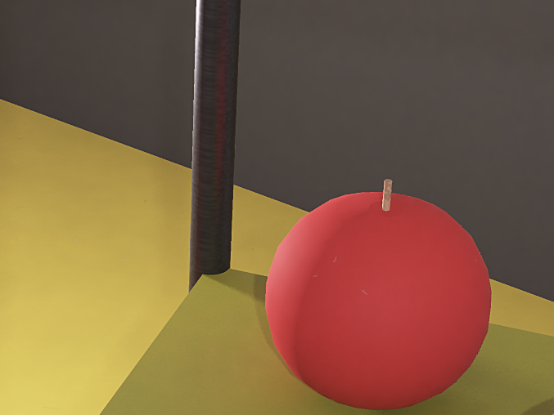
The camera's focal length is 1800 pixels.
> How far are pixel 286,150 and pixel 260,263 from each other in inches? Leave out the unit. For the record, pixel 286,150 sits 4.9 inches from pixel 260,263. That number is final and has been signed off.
4.9
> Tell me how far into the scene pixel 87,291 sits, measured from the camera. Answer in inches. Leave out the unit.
58.3
